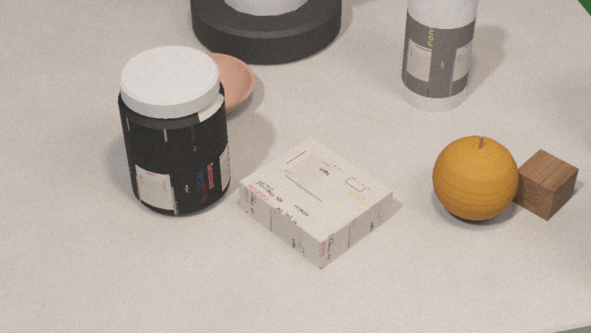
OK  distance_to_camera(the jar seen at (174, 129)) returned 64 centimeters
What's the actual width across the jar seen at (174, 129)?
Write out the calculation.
Distance ~ 64.0 cm, as given
Endpoints: (123, 134), (226, 125)
Apparent size = sqrt((226 - 123)**2 + (134 - 125)**2) = 103 px
Focal length ~ 920 px
Actual size = distance * apparent size / focal length = 64.0 * 103 / 920 = 7.2 cm
